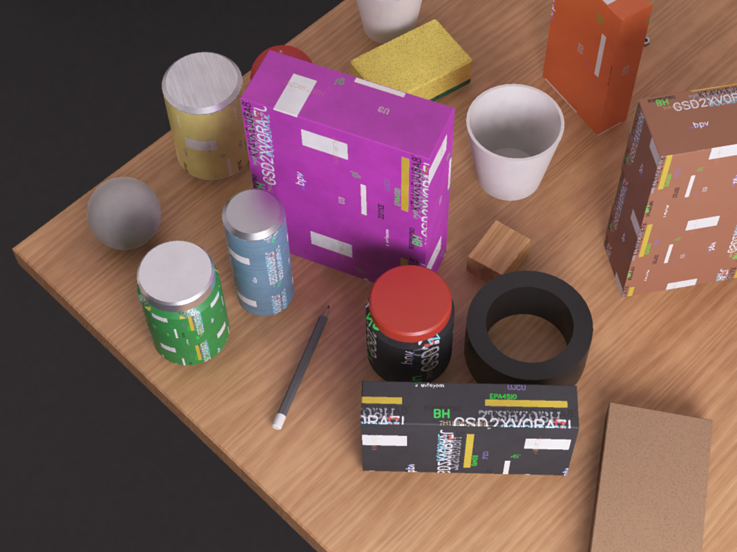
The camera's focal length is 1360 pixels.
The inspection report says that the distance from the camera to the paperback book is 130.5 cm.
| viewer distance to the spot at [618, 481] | 112.3 cm. |
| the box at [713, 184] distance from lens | 111.4 cm. |
